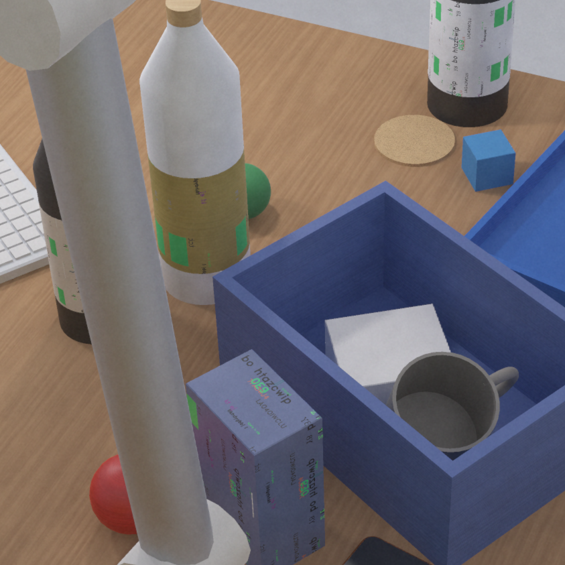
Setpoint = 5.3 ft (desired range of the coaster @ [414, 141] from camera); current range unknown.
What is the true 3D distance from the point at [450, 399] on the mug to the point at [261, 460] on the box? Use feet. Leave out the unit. 0.8
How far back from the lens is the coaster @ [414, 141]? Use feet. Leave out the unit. 5.7
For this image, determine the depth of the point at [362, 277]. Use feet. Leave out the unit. 5
